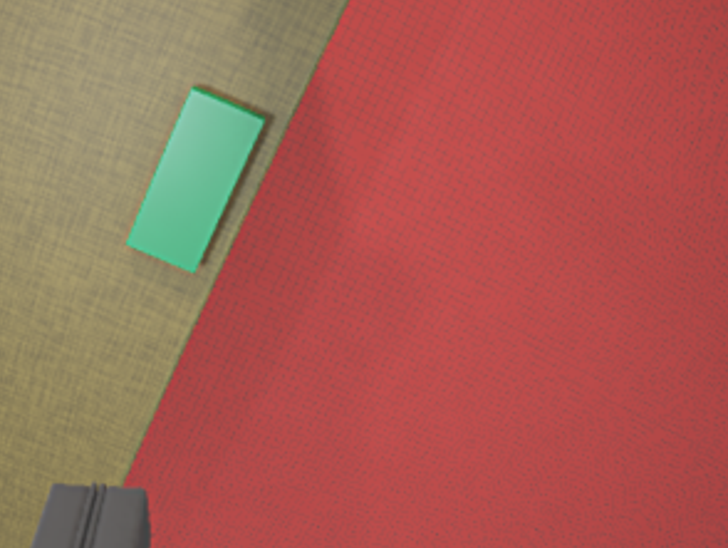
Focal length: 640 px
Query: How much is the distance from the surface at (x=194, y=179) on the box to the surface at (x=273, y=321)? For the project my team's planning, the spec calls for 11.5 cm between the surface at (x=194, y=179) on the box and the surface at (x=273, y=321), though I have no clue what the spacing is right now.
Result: about 110.4 cm
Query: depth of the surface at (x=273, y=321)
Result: about 144.7 cm
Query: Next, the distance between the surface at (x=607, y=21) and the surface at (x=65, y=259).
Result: about 132.8 cm
